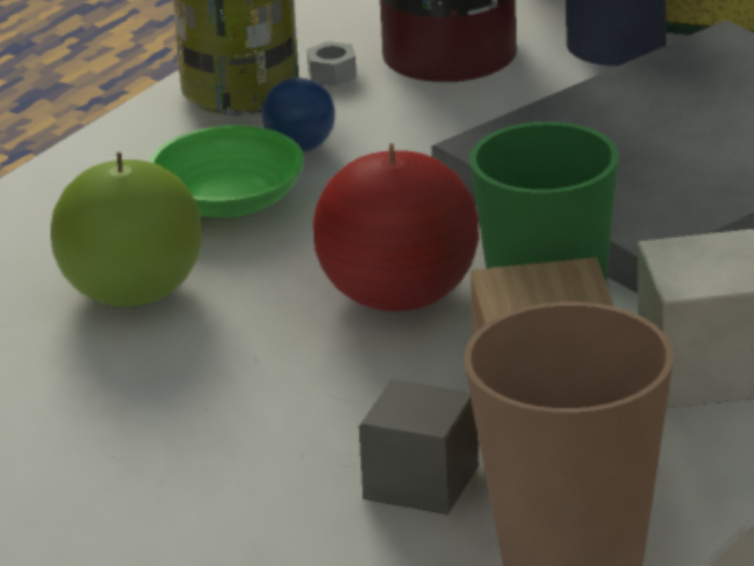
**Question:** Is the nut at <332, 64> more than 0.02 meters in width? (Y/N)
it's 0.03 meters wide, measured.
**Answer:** Y.

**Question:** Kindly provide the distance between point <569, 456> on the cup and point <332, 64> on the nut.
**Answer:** It comes to 0.59 meters.

